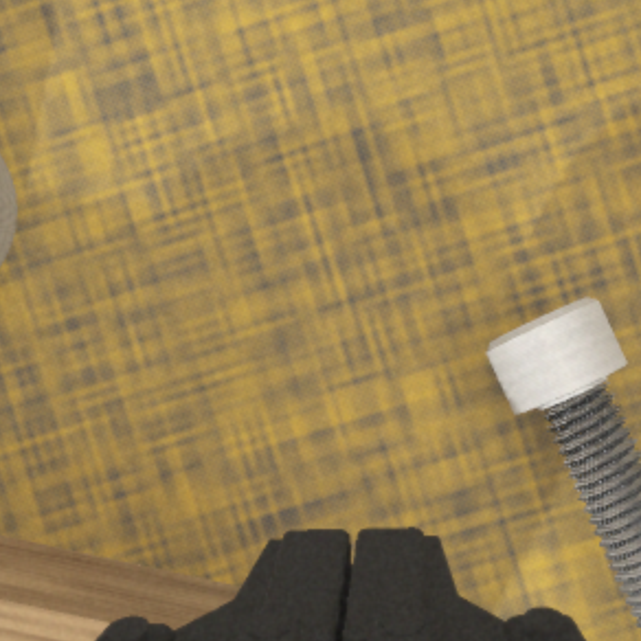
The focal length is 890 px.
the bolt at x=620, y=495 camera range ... 16.5 cm
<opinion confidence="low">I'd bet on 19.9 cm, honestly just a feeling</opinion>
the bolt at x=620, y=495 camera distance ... 16.5 cm
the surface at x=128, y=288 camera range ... 20.6 cm
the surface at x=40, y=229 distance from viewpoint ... 21 cm
